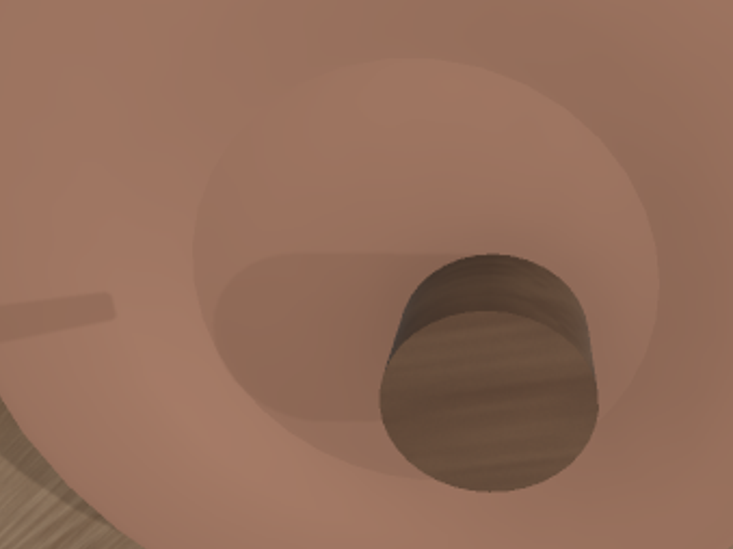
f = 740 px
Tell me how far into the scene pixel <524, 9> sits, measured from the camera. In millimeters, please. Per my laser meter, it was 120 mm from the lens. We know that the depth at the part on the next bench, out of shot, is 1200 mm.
120 mm.
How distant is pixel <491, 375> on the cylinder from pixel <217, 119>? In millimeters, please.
67 mm.
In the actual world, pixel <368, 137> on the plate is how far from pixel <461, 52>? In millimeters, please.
23 mm.
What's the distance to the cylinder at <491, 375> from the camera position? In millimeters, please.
127 mm.
